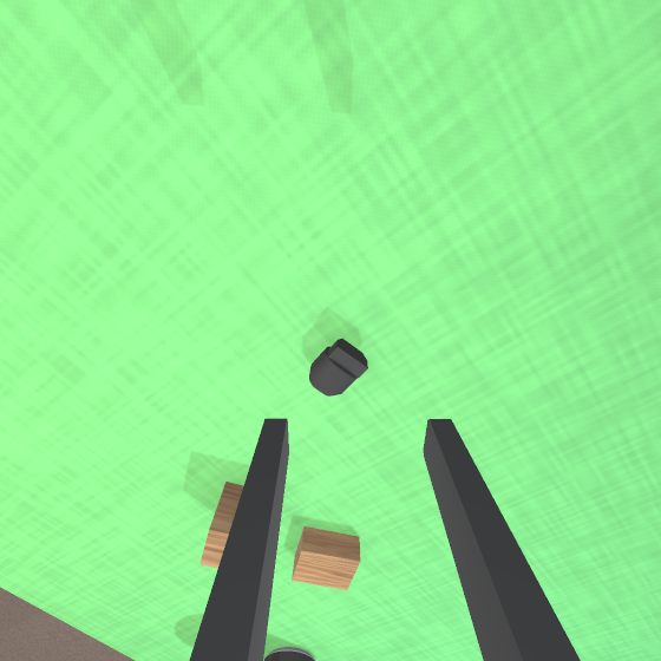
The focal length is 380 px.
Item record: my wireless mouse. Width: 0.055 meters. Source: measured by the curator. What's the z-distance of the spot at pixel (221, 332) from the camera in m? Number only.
0.218
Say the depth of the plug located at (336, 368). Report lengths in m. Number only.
0.203
